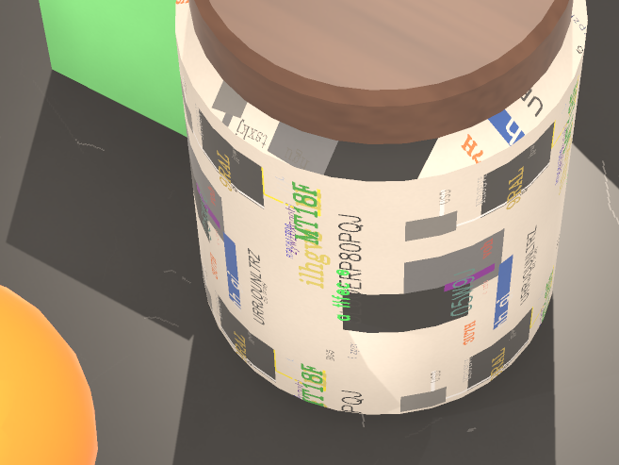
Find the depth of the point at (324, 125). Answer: 0.39 metres
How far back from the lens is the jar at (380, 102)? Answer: 0.383 metres
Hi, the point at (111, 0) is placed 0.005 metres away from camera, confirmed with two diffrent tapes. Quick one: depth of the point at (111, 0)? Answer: 0.005 metres can't be right. It looks like about 0.487 metres.
